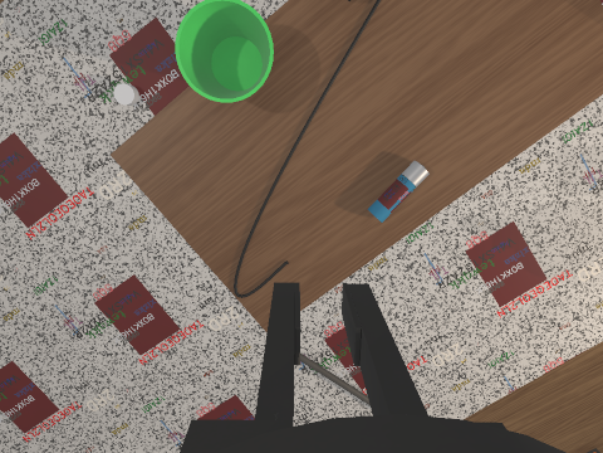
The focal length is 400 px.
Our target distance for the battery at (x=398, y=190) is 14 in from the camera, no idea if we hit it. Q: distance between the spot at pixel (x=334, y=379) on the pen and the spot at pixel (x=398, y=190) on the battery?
about 9.4 in

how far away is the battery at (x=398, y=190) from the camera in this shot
about 16.4 in

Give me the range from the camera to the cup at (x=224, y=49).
about 15.6 in

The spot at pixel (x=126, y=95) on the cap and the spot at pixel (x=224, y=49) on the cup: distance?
about 4.2 in

